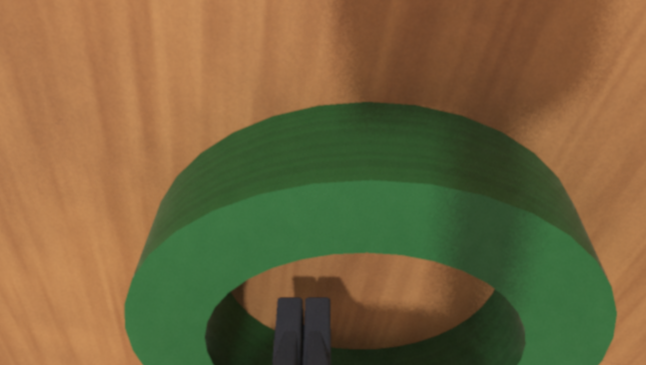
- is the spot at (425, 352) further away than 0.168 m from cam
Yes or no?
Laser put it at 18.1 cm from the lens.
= yes
